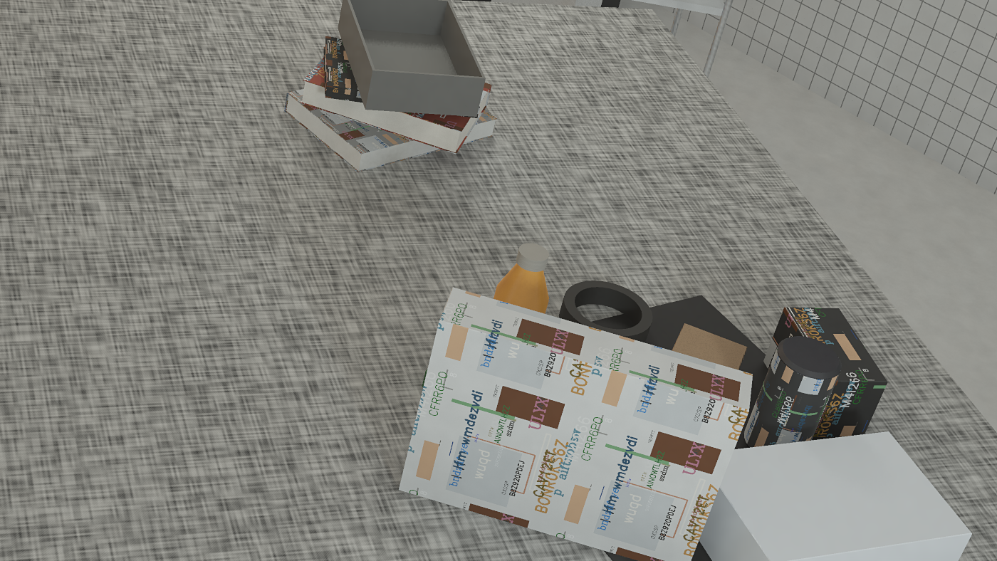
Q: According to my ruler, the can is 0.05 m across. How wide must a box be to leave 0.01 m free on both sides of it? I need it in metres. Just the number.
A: 0.07
